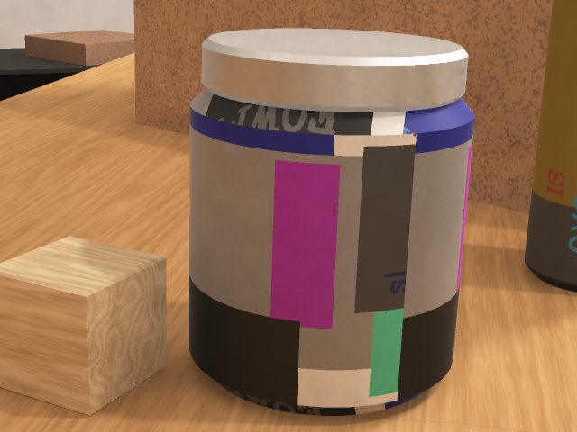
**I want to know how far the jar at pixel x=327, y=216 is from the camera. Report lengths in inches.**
Depth: 10.1 in.

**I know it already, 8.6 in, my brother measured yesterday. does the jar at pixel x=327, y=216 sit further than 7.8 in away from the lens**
Yes

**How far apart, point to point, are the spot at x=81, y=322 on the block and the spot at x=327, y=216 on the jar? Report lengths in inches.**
I get 2.5 in.

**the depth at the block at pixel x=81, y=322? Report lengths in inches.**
8.9 in from the camera.

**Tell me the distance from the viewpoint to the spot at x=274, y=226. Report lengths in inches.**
8.7 in.

